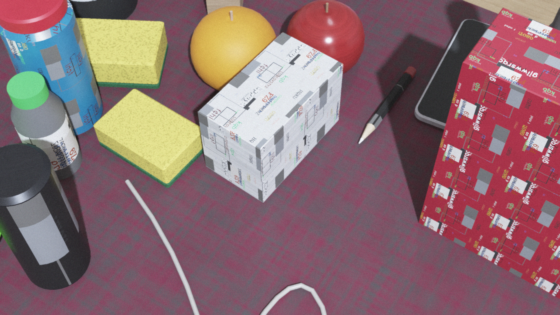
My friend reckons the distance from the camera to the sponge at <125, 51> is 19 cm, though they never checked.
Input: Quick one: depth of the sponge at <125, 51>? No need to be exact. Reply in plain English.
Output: It's 71 cm away.
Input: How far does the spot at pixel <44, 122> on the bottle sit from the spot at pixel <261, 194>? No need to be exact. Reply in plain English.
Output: Around 19 cm.
